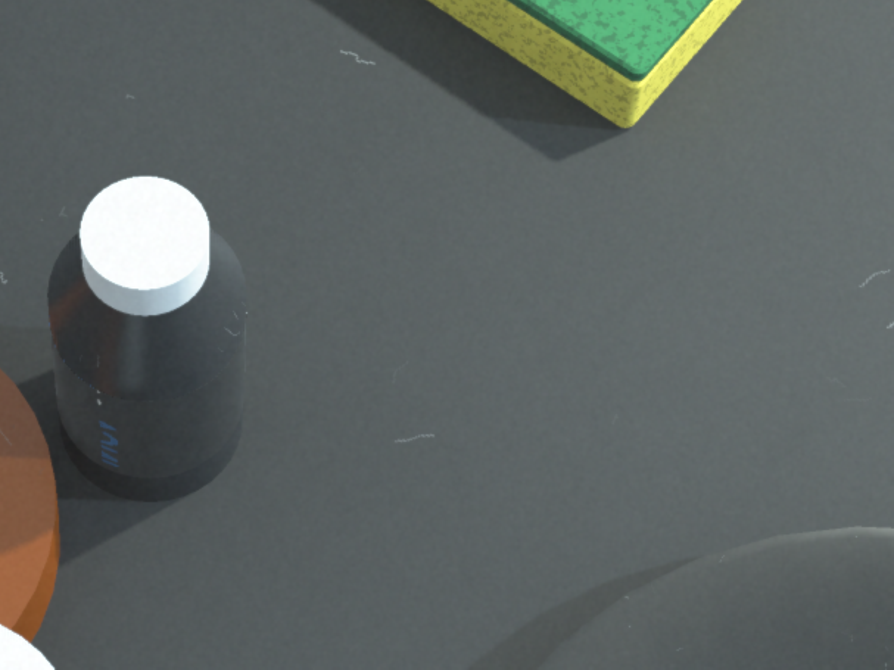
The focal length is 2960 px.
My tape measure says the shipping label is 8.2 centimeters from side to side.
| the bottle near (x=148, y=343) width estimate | 4.6 centimeters. |
